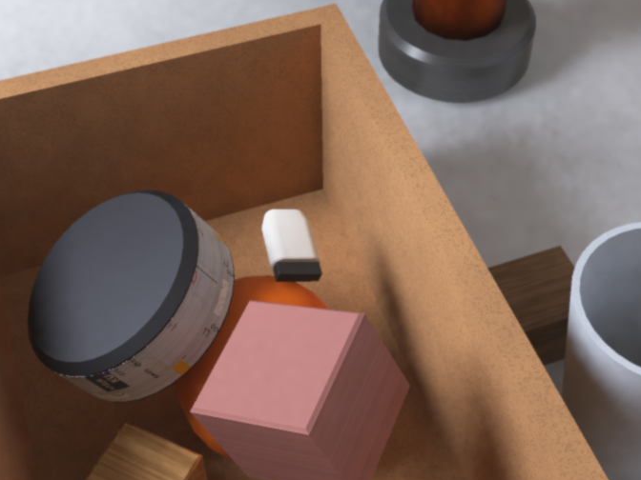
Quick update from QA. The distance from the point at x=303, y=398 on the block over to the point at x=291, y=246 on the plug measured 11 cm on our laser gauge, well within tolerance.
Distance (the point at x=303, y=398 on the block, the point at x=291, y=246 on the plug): 11 cm
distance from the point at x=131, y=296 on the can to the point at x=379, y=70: 27.7 cm
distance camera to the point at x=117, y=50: 64.1 cm
